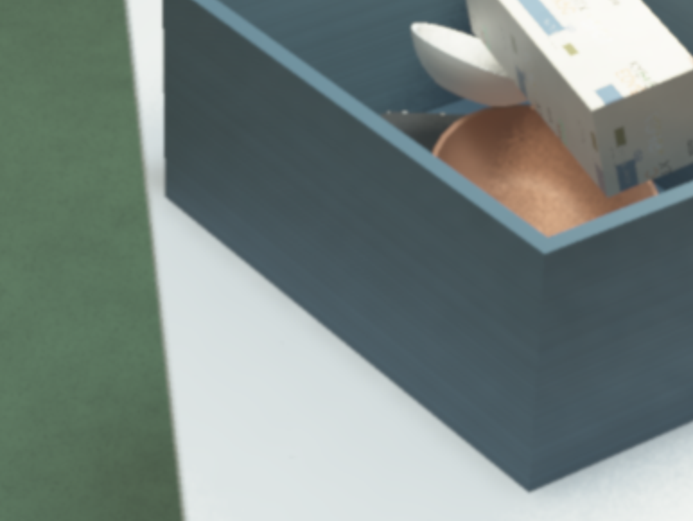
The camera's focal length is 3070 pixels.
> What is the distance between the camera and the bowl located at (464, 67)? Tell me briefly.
Looks like 2 meters.
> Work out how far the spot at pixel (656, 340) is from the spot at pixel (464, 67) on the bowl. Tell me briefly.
The distance is about 0.26 meters.
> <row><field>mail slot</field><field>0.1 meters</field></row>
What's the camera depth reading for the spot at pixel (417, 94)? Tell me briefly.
That's 2.18 meters.
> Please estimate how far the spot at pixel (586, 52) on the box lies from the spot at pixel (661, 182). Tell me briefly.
I get 0.24 meters.
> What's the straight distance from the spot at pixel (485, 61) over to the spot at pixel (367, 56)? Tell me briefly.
Just about 0.1 meters.
